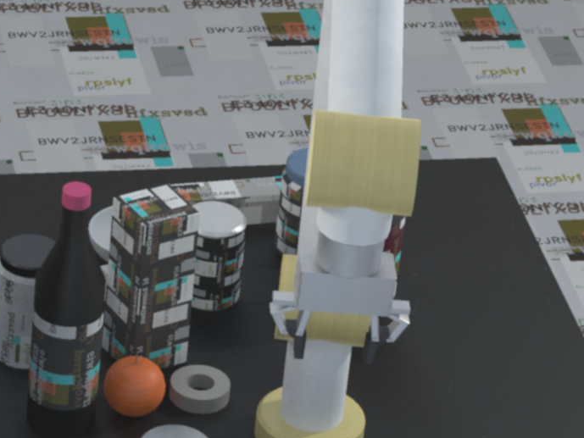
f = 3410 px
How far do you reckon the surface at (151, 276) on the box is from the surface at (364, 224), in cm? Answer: 63 cm
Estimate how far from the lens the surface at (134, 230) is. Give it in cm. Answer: 375 cm
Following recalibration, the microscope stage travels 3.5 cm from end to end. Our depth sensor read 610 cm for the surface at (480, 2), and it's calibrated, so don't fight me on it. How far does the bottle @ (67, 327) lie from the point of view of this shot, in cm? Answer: 366 cm
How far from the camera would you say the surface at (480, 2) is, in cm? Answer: 610 cm
